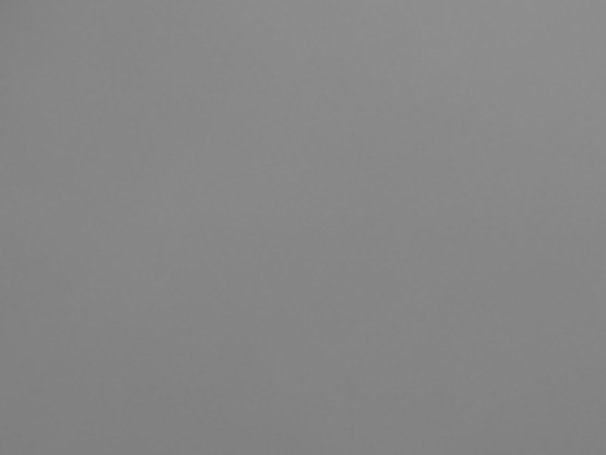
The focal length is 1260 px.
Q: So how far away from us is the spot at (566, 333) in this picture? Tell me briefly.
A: The depth of the spot at (566, 333) is 7.3 inches.
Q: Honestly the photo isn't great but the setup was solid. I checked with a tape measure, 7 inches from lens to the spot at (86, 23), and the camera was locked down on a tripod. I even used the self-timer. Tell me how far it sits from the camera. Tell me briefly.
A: The range from the camera to the spot at (86, 23) is 7 inches.
